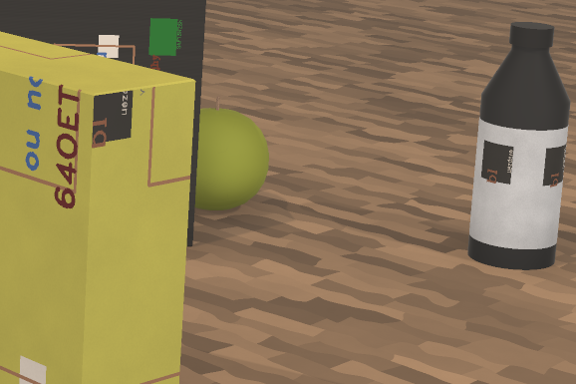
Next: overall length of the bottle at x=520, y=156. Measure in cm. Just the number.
17.1
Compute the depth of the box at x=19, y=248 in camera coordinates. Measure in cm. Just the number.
82.2
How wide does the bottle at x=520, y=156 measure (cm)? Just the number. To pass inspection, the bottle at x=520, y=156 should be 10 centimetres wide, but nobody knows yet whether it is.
6
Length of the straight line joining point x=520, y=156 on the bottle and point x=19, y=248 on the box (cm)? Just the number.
54.4
